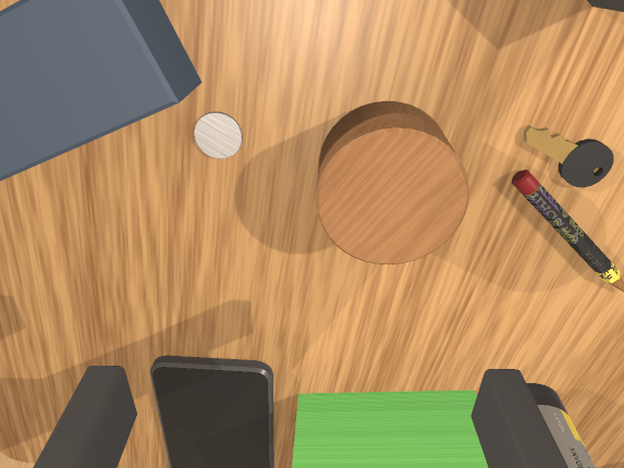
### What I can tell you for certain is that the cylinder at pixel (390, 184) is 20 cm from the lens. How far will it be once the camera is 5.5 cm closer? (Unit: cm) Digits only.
14.5

